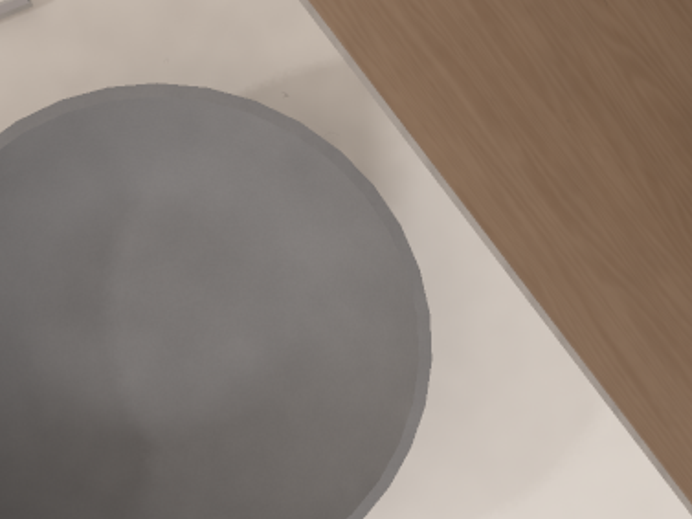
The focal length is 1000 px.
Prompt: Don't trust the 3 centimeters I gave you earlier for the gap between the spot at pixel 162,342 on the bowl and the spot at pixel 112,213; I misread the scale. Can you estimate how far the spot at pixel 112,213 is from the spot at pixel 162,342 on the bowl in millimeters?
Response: 36

